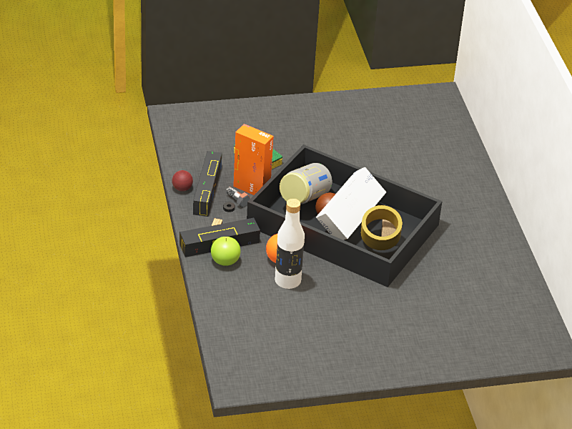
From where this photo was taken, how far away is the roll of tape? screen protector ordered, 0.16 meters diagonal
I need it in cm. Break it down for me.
Real span: about 9.3 cm
Opposite edges: (361, 227), (401, 227)
Apparent span = 401 - 361 = 40 px
Focal length: about 1670 px
Distance = focal length * real span / apparent span = 1670 * 9.3 / 40 = 388.3 cm
